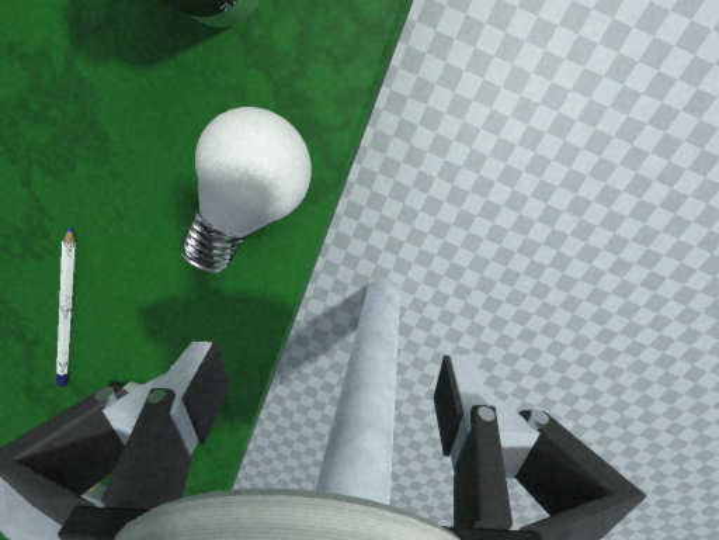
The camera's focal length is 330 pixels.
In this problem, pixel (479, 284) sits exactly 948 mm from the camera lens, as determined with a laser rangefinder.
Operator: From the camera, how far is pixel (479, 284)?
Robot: 948 mm
